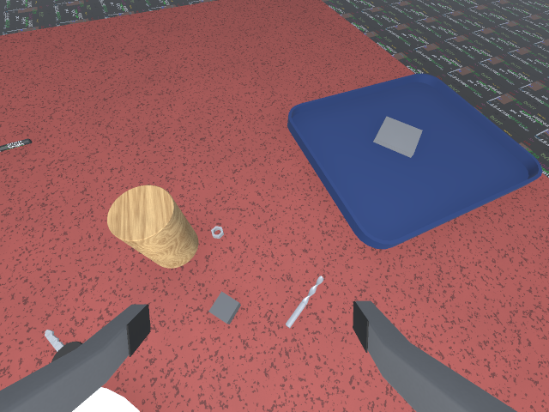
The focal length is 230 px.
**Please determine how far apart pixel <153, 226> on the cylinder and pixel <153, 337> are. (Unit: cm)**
The straight-line distance between pixel <153, 226> on the cylinder and pixel <153, 337> is 11.9cm.

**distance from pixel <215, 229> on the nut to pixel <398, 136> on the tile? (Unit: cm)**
From pixel <215, 229> on the nut to pixel <398, 136> on the tile it is 30.7cm.

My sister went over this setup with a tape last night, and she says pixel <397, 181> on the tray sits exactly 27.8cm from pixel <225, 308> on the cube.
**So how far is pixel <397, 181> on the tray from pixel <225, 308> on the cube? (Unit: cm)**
Measured in 3D, the distance from pixel <397, 181> on the tray to pixel <225, 308> on the cube is 27.8cm.

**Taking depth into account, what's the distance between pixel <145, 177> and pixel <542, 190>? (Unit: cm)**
Taking depth into account, pixel <145, 177> and pixel <542, 190> are 56.3cm apart.

